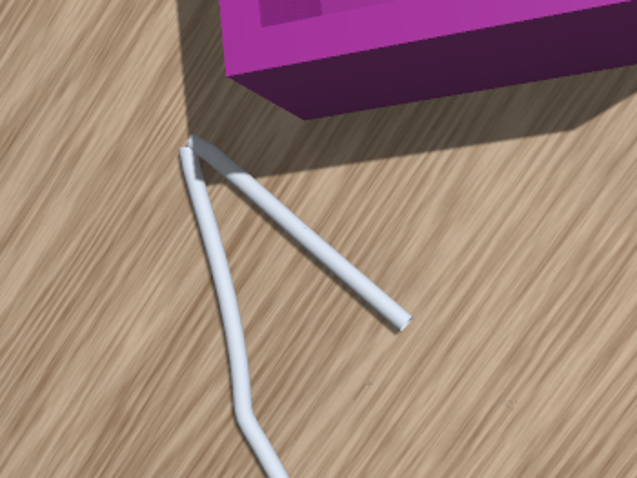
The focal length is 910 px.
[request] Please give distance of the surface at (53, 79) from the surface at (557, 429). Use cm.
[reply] approx. 13.9cm
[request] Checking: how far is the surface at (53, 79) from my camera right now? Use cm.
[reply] approx. 21.8cm
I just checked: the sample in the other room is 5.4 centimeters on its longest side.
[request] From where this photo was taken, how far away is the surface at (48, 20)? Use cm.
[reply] approx. 21.9cm
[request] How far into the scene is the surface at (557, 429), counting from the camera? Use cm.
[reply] approx. 17.5cm
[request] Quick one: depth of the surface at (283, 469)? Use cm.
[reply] approx. 19cm
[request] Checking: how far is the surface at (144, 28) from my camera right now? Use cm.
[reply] approx. 21.1cm
